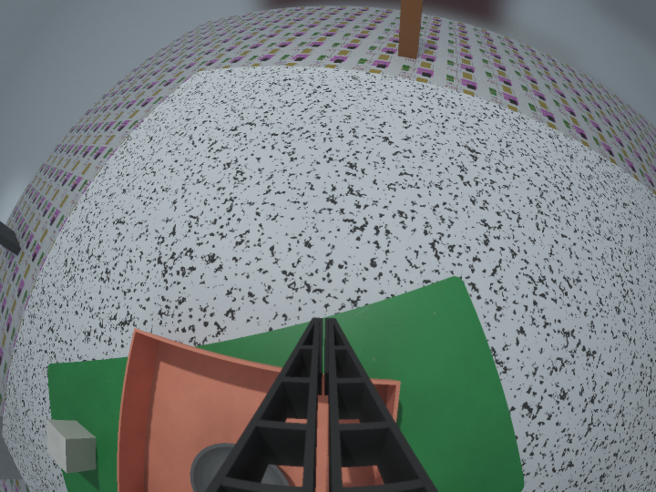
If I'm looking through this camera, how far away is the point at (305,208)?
approx. 9.3 inches
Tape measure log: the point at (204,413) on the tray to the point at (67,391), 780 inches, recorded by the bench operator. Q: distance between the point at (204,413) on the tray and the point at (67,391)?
About 8.1 inches, going by the photo. Is 780 inches a typo?
